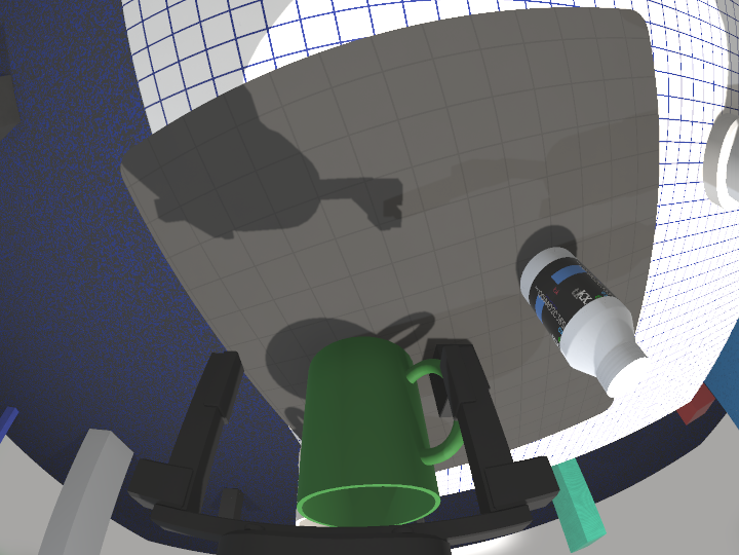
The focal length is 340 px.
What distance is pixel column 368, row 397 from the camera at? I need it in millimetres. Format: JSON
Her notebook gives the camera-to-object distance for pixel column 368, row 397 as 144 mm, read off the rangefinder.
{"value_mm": 144}
